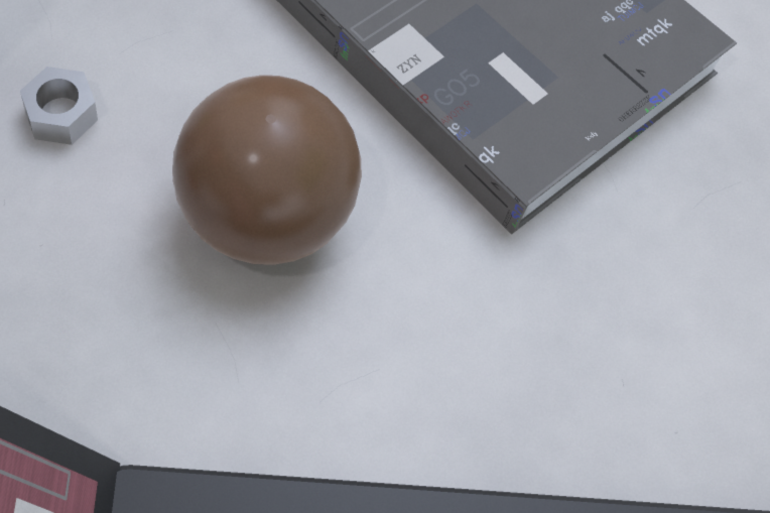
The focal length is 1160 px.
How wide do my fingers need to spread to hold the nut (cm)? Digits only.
2.6
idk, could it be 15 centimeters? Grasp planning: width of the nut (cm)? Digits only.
2.6
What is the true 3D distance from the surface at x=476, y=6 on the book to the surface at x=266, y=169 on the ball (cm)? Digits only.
13.9
